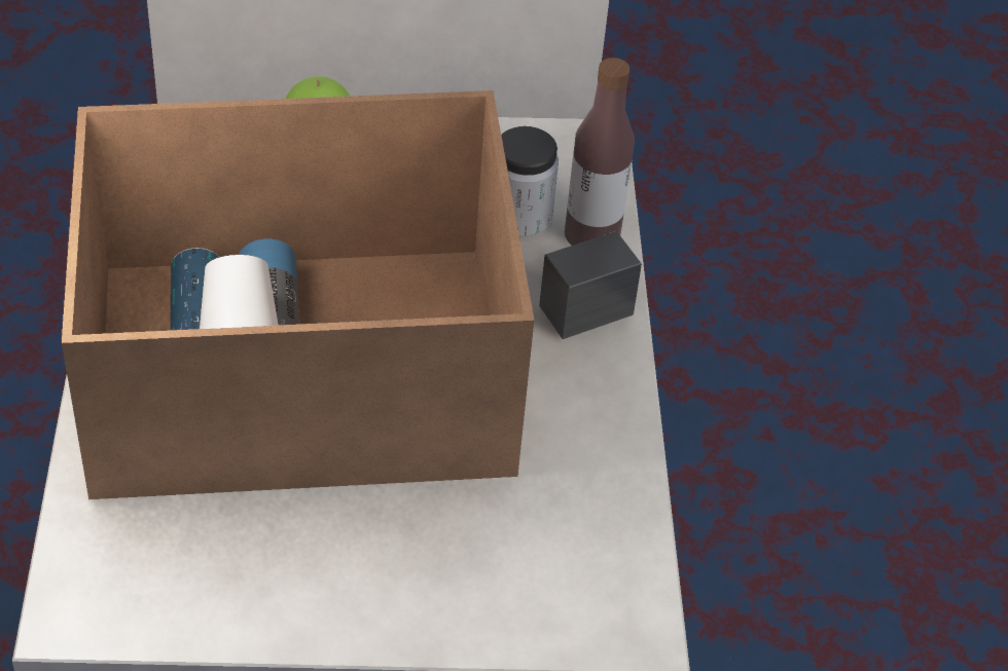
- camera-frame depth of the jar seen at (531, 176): 1.85 meters
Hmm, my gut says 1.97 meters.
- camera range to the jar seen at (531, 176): 1.85 meters
